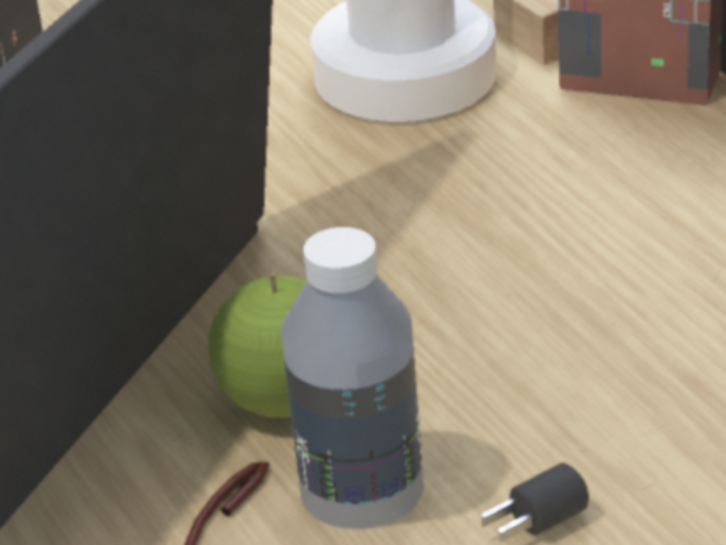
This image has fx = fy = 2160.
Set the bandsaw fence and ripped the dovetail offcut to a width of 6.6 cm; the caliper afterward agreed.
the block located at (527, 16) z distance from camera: 130.1 cm
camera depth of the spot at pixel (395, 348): 92.5 cm
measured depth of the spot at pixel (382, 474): 95.5 cm
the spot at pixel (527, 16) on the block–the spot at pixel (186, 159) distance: 32.4 cm
